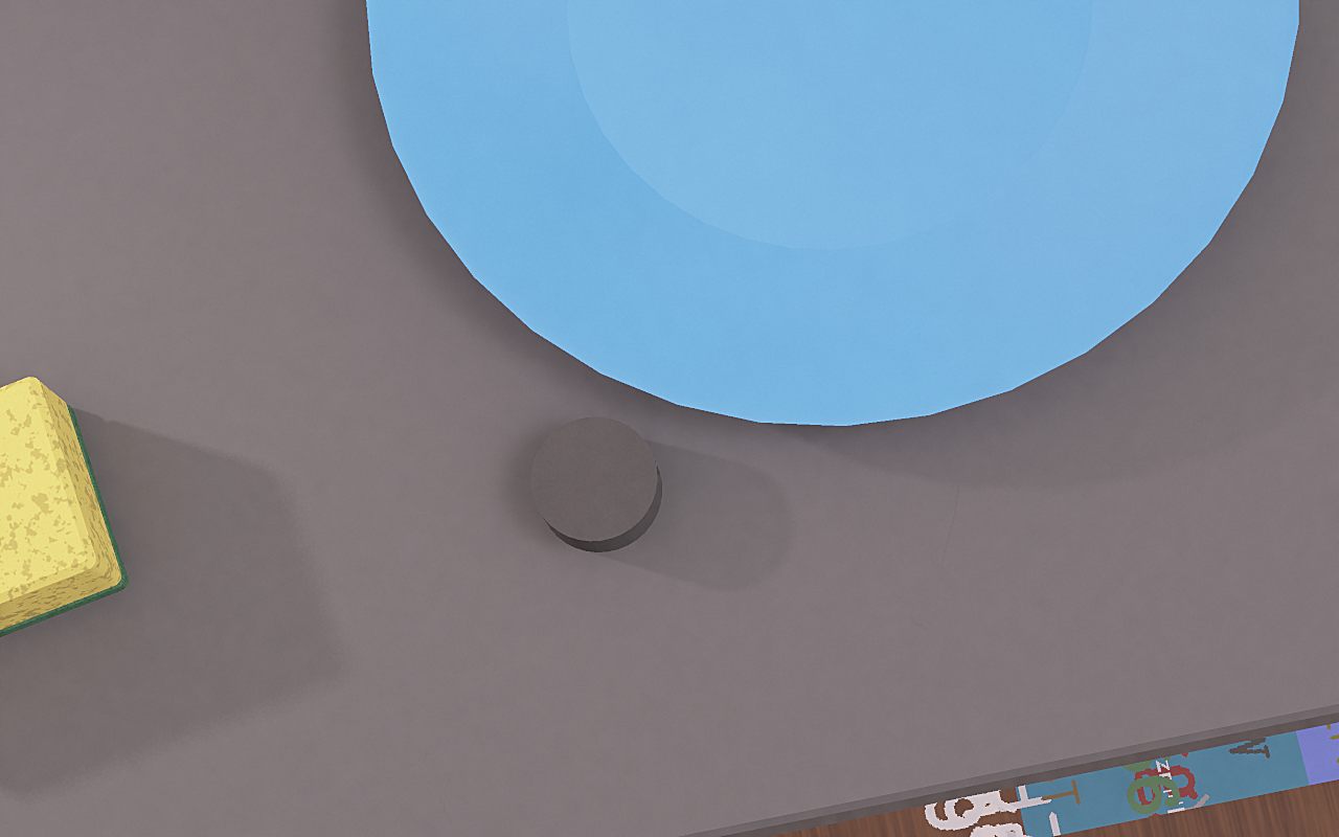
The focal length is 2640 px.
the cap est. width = 3.4 centimetres
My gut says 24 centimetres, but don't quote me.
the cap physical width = 3.4 centimetres
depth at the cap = 71.3 centimetres
